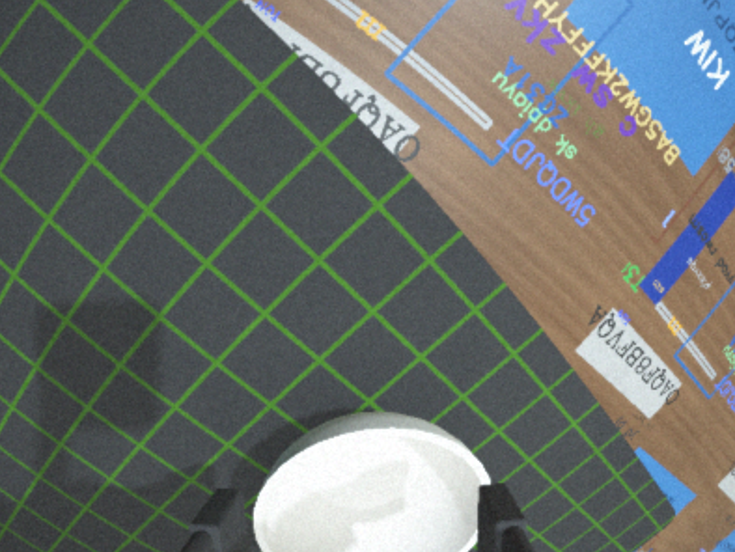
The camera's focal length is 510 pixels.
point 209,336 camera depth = 7 inches
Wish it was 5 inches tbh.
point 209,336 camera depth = 7 inches
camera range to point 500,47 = 6 inches
